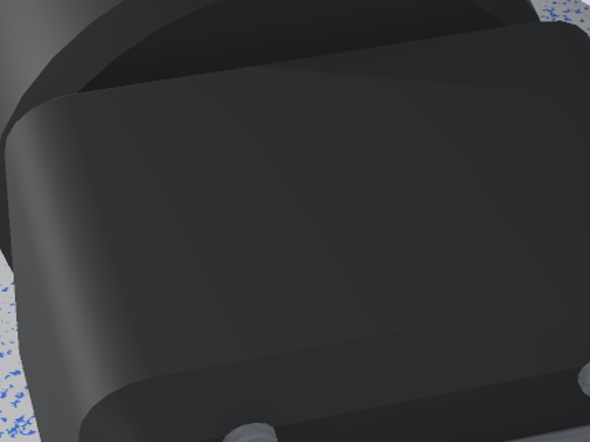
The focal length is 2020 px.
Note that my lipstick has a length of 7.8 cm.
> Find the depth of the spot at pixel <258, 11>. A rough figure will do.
Close to 20 cm.
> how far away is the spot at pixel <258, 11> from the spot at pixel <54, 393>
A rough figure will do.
That's roughly 4 cm.
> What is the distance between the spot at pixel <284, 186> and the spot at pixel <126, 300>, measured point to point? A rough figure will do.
Estimated: 2 cm.
